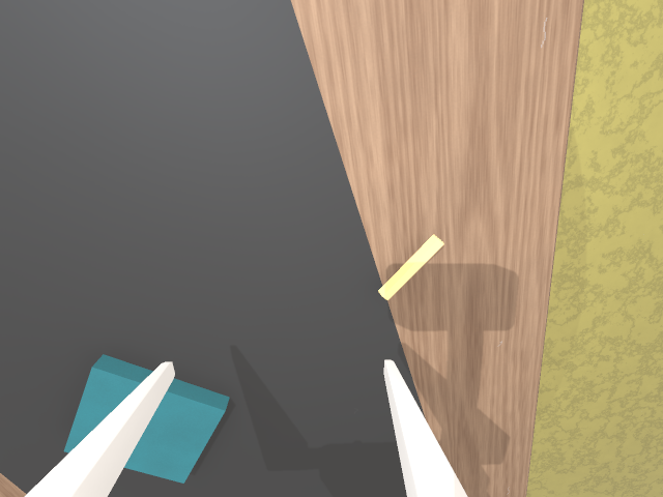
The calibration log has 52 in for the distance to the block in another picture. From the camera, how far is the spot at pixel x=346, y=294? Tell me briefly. The distance from the camera to the spot at pixel x=346, y=294 is 6.2 in.
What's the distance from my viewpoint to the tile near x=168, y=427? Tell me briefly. Relative to the camera, the tile near x=168, y=427 sits at a depth of 6.9 in.
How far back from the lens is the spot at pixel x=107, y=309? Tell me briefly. Along the camera's viewing axis, the spot at pixel x=107, y=309 is 6.1 in out.
